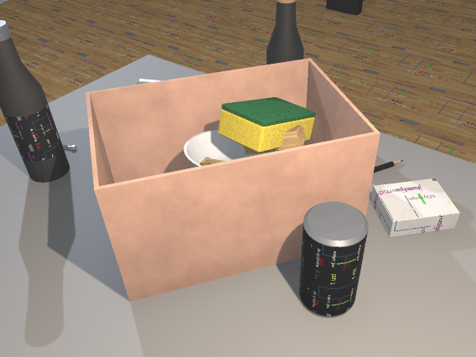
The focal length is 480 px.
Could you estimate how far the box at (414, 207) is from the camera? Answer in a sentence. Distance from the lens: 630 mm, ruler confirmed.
The box at (414, 207) has a depth from the camera of 630 mm.
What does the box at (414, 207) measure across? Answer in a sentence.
Edge to edge, the box at (414, 207) spans 100 mm.
